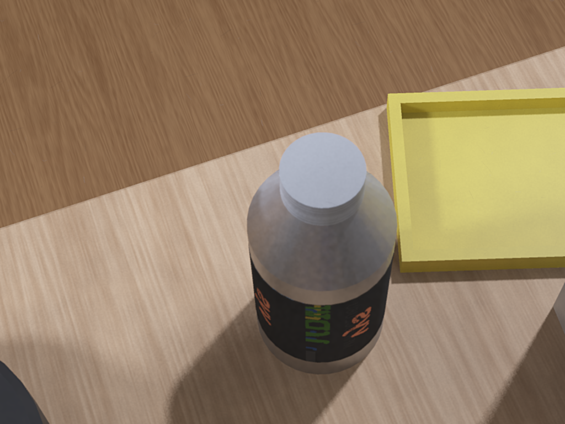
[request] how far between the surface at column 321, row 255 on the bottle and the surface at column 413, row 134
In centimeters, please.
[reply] Approximately 15.7 cm.
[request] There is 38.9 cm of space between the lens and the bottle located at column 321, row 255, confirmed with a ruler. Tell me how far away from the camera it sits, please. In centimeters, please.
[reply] 38.9 cm.
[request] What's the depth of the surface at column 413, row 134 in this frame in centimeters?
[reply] Approximately 52.8 cm.
